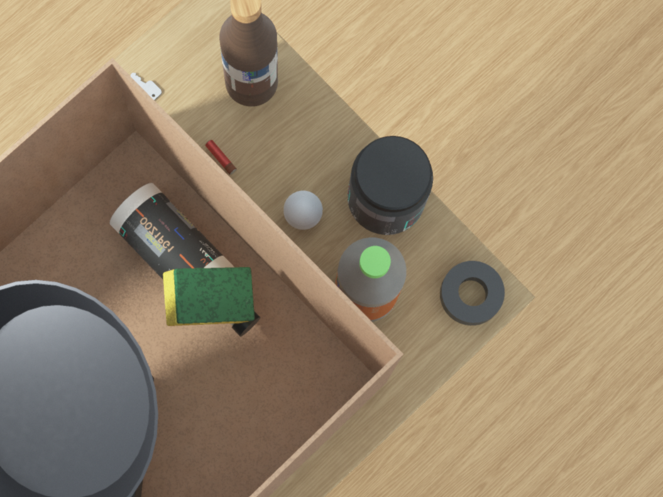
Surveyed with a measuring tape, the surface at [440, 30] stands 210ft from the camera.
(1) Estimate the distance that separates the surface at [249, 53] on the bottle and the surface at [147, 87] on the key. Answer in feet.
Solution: 0.6ft
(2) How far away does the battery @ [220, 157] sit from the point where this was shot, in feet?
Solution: 5ft
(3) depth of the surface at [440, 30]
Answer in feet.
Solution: I think there's been a mix-up: it looks like 8.3ft, not 210ft.
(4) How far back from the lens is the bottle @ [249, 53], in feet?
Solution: 4.6ft
